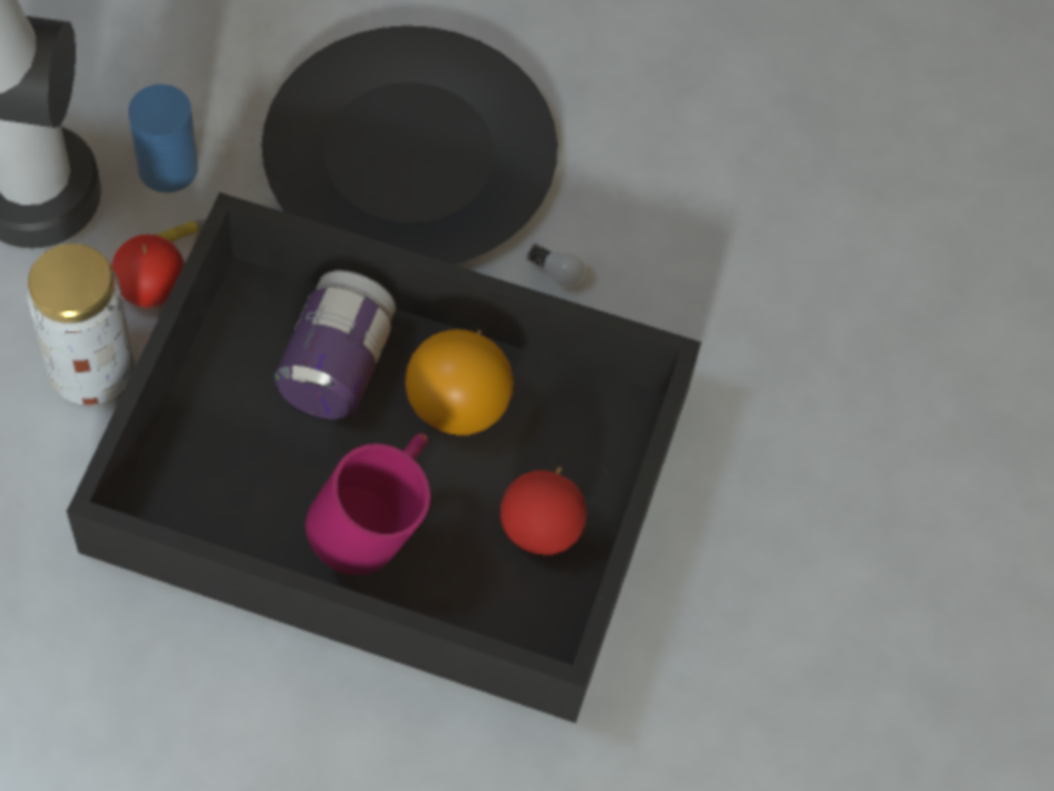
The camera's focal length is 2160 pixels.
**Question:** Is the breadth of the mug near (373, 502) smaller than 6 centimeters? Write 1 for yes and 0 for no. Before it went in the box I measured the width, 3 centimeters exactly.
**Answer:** 1

